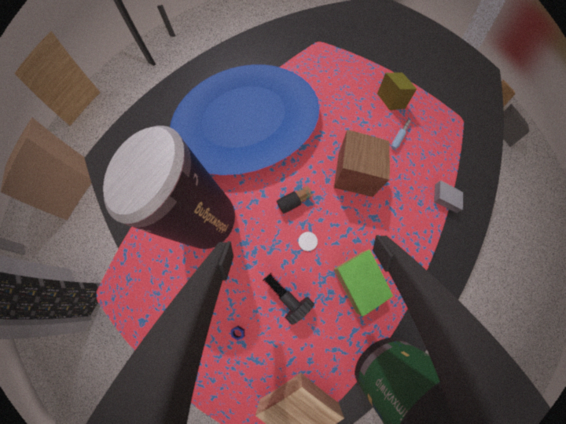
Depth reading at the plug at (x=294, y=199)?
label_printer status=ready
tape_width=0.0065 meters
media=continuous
Around 0.202 meters.
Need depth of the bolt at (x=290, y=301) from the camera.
Around 0.169 meters.
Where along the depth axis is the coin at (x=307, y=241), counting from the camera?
Around 0.202 meters.
